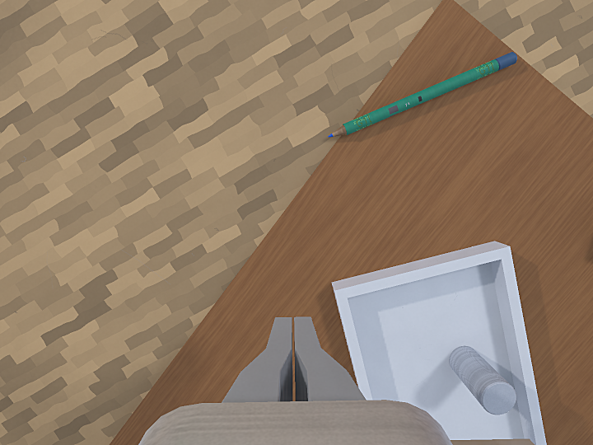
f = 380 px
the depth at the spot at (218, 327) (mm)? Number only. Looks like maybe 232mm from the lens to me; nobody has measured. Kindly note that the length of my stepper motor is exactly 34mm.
297

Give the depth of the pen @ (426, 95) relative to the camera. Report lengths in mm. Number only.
267

